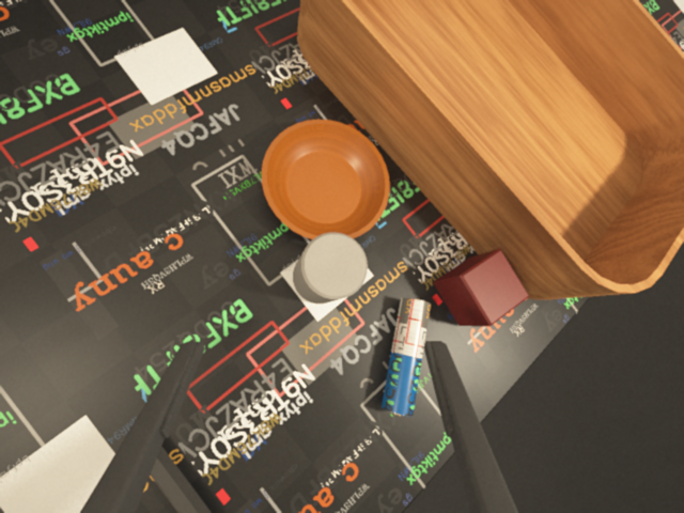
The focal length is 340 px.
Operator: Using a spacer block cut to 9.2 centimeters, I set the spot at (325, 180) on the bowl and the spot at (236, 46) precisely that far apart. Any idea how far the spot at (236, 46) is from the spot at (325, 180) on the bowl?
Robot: 9.2 centimeters
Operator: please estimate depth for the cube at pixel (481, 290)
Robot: 16.5 centimeters
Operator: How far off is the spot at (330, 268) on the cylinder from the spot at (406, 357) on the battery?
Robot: 6.2 centimeters
